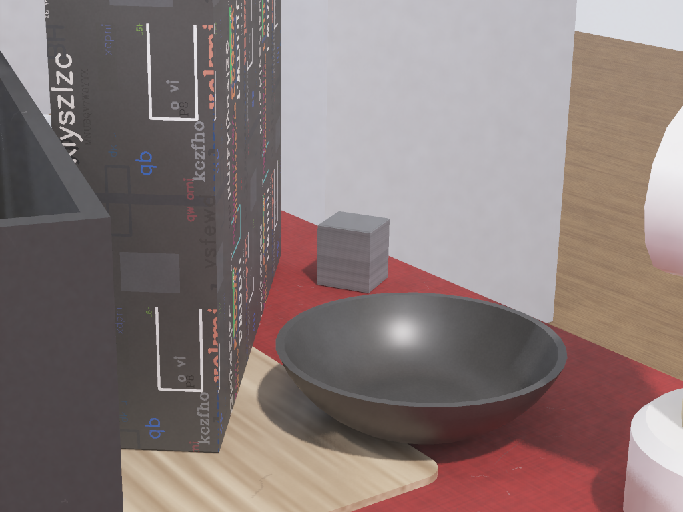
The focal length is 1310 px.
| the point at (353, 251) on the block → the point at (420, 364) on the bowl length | 10.2 centimetres |
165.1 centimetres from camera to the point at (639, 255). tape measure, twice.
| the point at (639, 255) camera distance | 165.1 centimetres |
